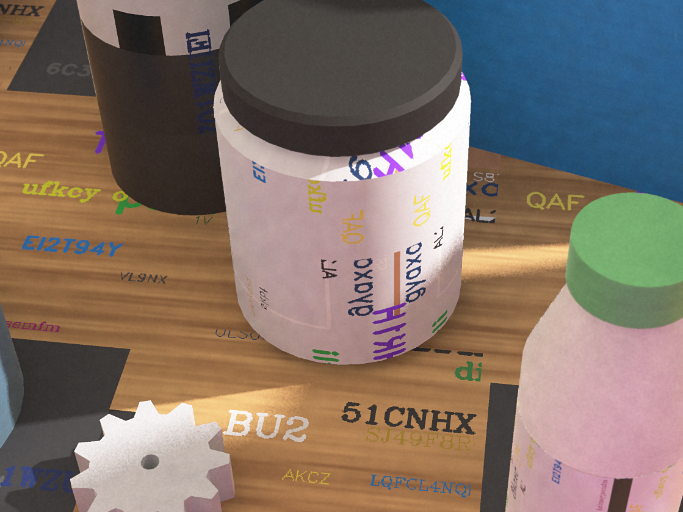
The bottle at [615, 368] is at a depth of 283 mm.
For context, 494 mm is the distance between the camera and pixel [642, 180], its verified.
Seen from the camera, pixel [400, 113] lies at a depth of 365 mm.
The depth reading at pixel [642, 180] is 494 mm.
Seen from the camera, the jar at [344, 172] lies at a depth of 373 mm.
